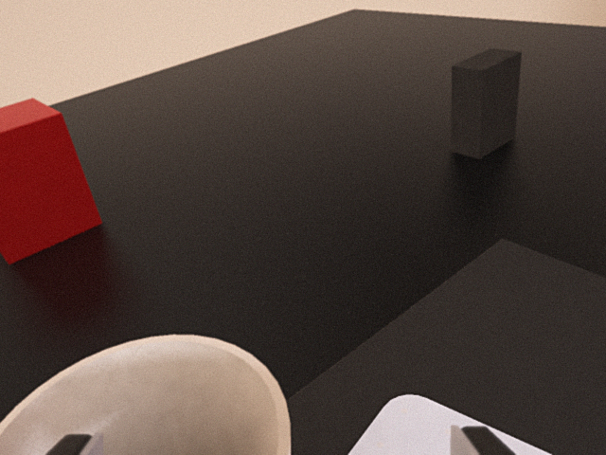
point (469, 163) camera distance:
2469 millimetres
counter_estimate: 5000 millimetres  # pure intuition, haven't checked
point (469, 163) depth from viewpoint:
2469 millimetres
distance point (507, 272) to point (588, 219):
1850 millimetres
